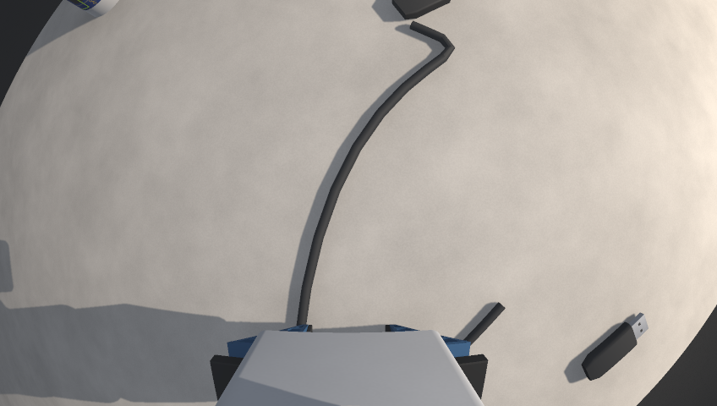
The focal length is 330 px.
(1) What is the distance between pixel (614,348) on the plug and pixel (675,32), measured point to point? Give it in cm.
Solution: Approximately 22 centimetres.
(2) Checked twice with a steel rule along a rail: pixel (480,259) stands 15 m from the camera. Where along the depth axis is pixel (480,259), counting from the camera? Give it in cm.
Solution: About 15 centimetres, going by the photo. Is 15 m a typo?
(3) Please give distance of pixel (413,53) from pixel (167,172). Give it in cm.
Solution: 15.4 centimetres
